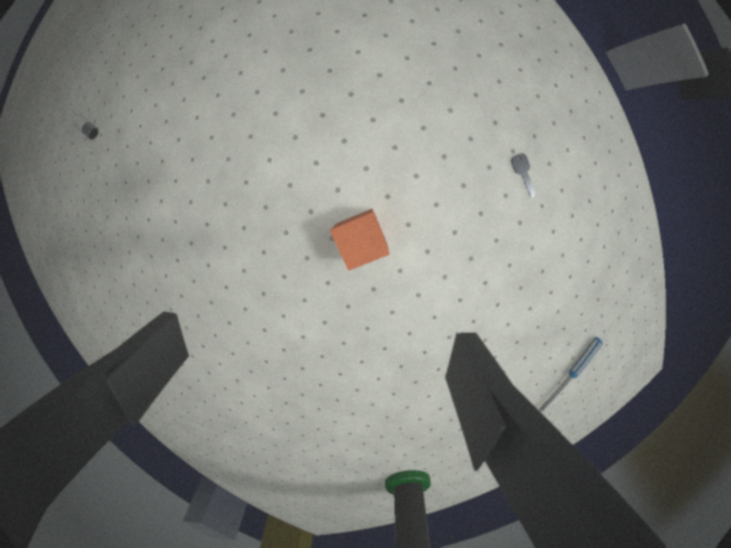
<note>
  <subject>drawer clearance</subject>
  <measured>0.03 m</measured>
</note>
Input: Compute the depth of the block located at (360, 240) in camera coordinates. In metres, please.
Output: about 0.24 m
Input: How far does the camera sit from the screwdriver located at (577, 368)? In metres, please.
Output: about 0.32 m
